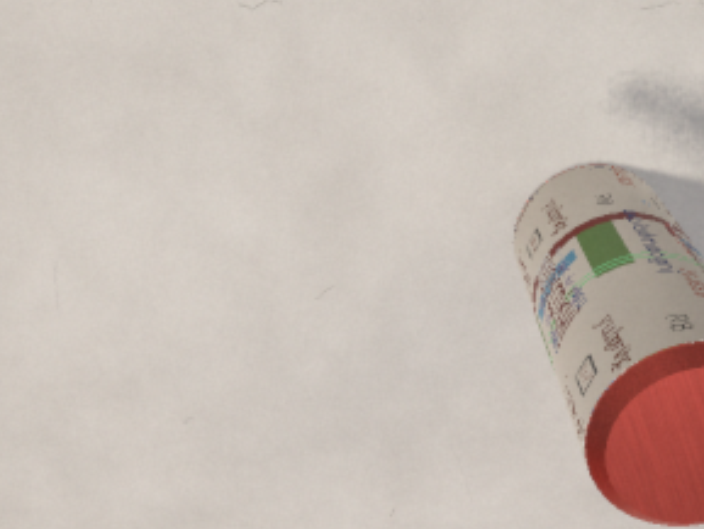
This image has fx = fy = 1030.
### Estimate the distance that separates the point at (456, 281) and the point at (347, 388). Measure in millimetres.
60 mm.

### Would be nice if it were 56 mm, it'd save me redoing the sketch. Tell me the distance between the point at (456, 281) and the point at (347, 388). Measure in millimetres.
60 mm.

